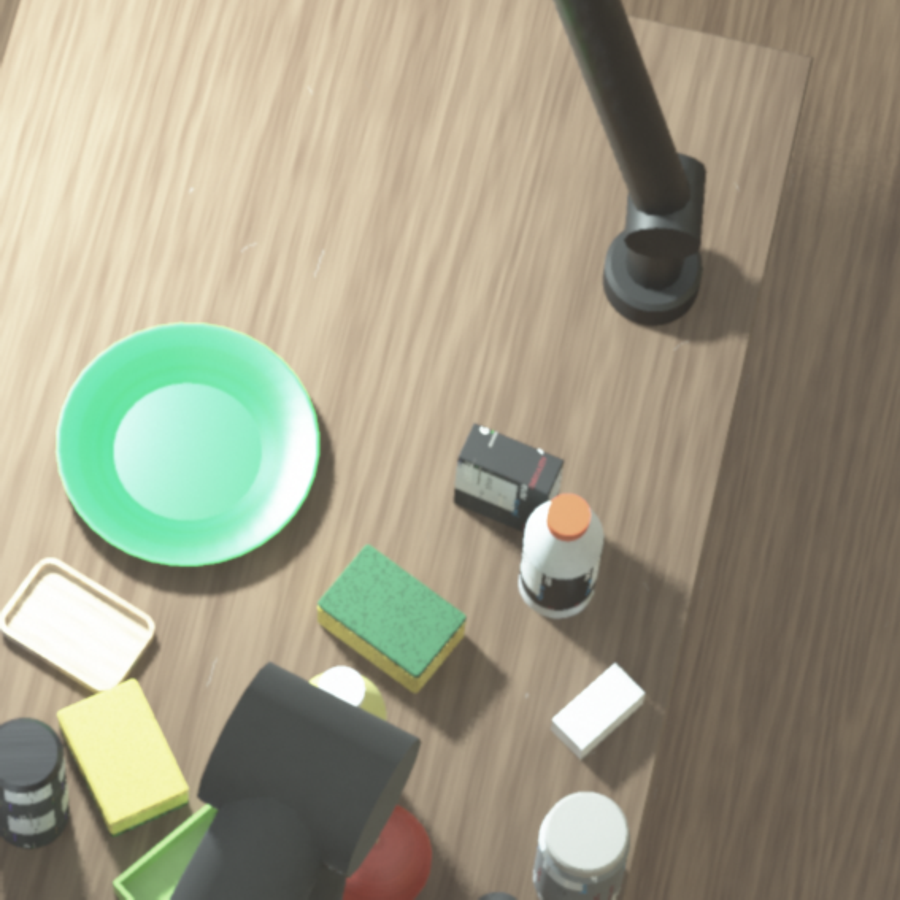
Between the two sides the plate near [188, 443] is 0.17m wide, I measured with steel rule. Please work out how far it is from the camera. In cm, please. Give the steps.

True size ≈ 17.0 cm (given)
Edge pixels: (57, 444), (316, 444)
Apparent size = 316 - 57 = 259 px
Focal length ≈ 5010 px
Depth = focal length · true size / apparent size = 5010 · 17.0 / 259 = 328.8 cm
